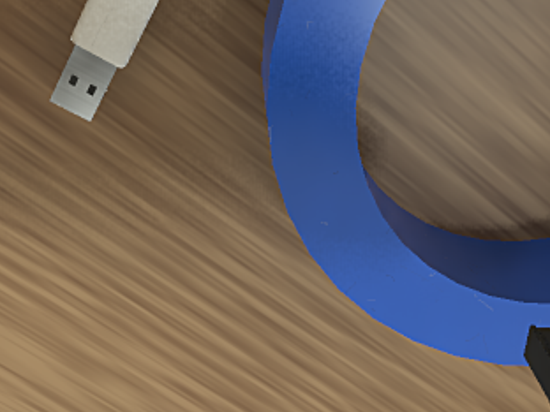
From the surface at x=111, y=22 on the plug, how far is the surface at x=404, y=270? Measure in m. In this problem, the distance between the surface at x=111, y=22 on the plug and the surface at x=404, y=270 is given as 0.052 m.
0.052 m.
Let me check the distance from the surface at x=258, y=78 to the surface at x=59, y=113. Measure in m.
Approximately 0.031 m.
